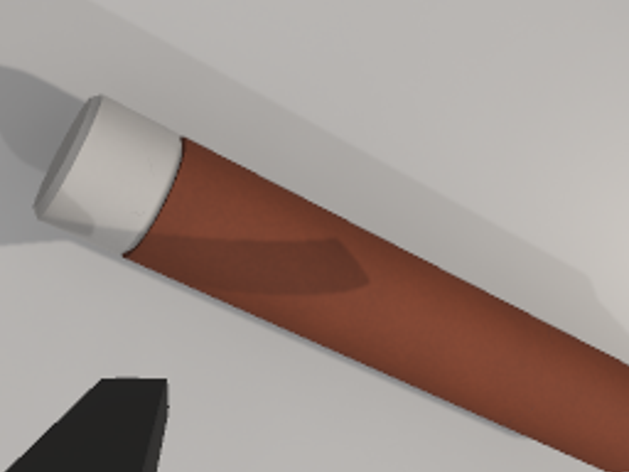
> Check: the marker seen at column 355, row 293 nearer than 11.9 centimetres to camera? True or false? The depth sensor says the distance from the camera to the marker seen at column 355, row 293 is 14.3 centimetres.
false
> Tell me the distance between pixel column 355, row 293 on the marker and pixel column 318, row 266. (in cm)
approx. 0.9 centimetres
